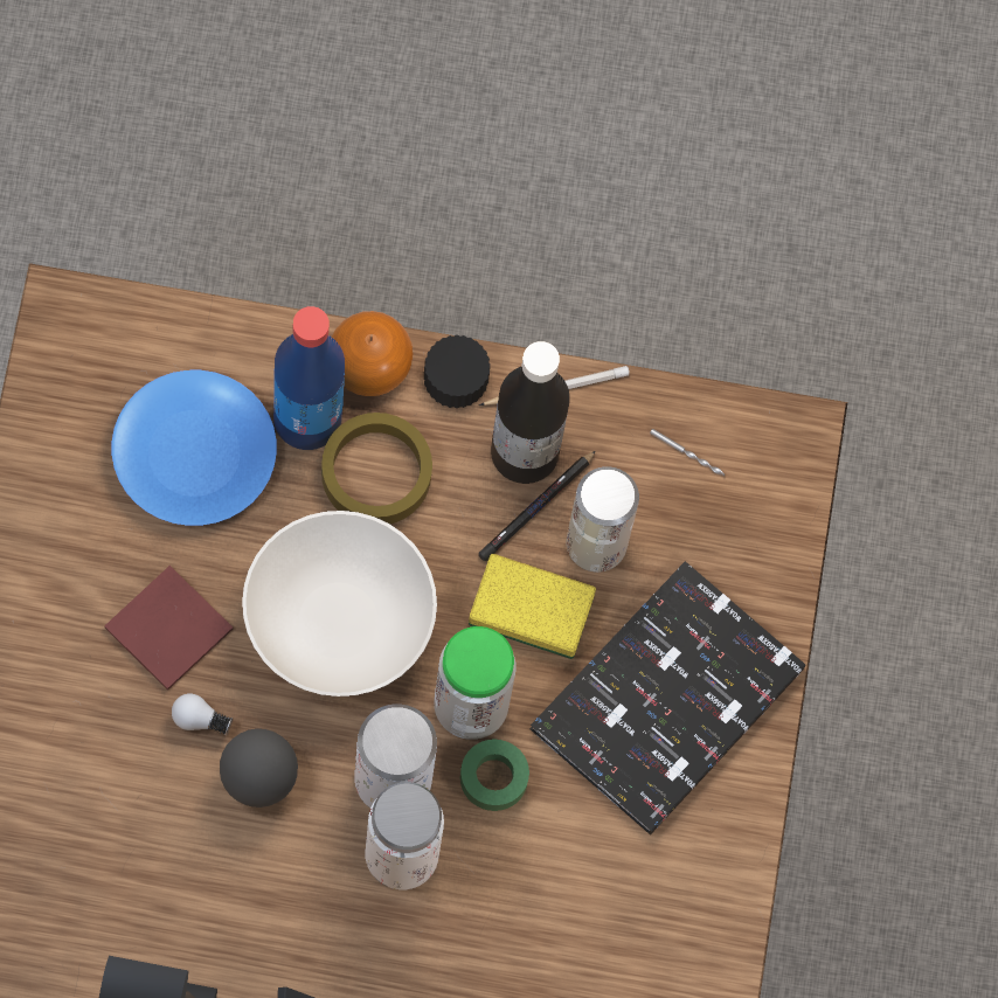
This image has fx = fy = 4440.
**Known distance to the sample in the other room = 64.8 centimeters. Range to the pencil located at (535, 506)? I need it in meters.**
3.86

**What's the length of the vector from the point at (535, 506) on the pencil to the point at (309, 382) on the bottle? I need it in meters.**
0.25

